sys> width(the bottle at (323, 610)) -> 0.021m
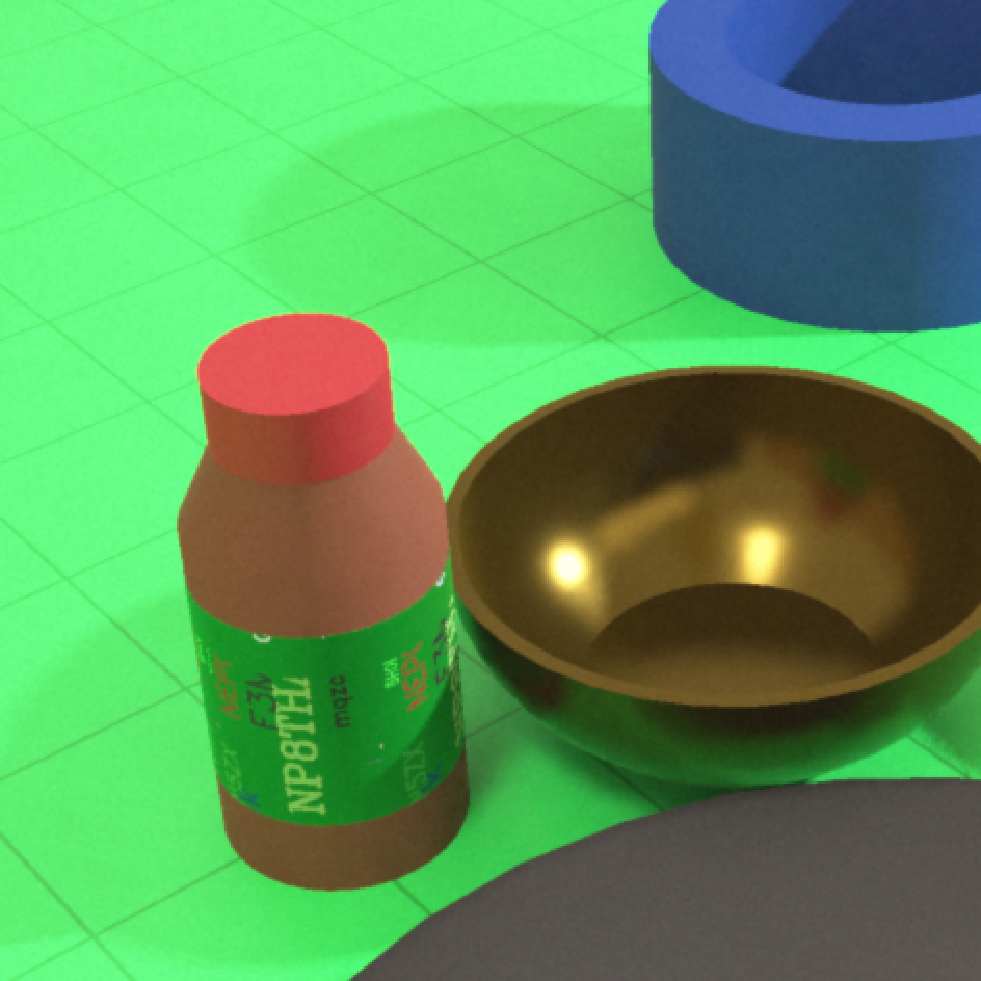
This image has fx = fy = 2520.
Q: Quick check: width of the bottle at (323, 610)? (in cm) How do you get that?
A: True size = 2.1 cm (as stated)
No estimate is needed, so the answer is 2.1 cm.
